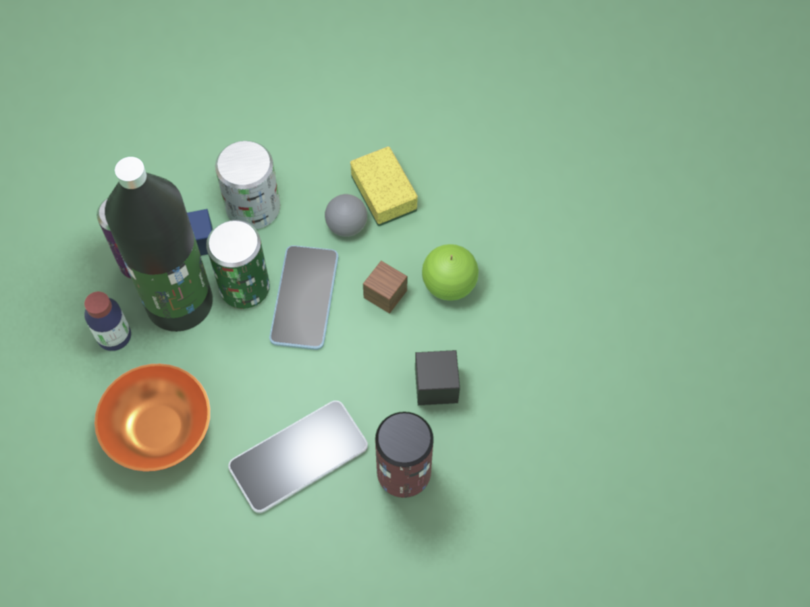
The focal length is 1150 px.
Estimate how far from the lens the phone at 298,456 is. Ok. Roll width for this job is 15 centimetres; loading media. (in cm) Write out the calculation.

Physical size ≈ 15.9 cm
Endpoints: (241, 489), (354, 422)
Size in pixels = √((354 - 241)² + (489 - 422)²) = 131 px
Distance = focal length × physical size / size in pixels = 1150 × 15.9 / 131 = 139.6 cm
